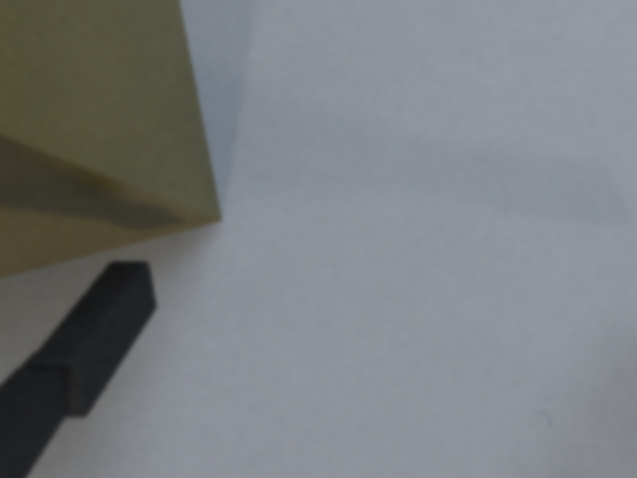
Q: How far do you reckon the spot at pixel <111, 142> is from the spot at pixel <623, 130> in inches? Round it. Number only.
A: 3
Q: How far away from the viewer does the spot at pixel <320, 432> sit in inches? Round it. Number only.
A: 6
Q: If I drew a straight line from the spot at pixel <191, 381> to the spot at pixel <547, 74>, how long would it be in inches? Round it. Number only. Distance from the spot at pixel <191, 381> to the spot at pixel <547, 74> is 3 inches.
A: 3
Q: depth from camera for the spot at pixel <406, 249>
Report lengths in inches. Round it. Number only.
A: 6
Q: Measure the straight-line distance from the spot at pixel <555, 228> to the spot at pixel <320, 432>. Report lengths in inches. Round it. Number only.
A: 2
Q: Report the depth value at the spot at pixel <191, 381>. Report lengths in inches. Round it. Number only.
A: 6
